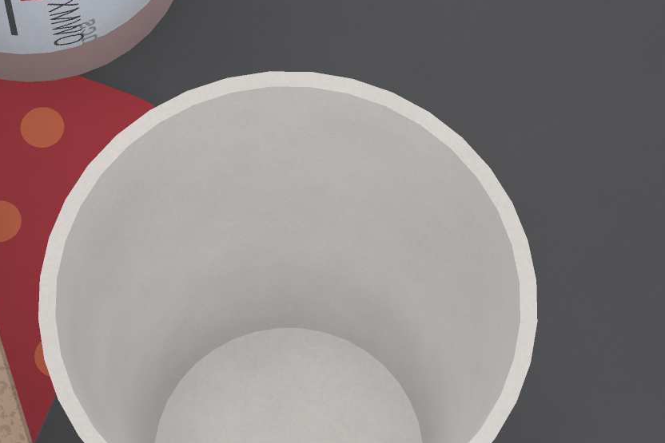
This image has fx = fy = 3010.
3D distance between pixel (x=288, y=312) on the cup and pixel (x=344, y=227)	0.04 m
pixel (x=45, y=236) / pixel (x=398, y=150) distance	0.11 m
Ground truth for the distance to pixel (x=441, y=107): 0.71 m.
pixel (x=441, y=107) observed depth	0.71 m
